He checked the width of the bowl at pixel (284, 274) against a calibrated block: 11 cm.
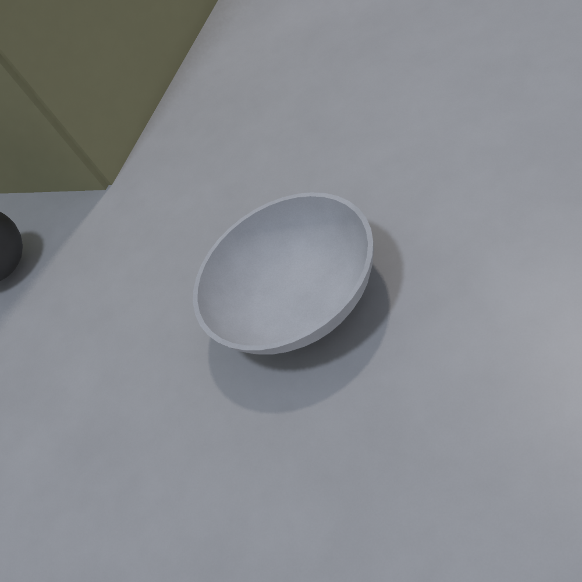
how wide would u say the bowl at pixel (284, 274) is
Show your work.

Physical size = 11.0 cm, as given
Answer: 11.0 cm
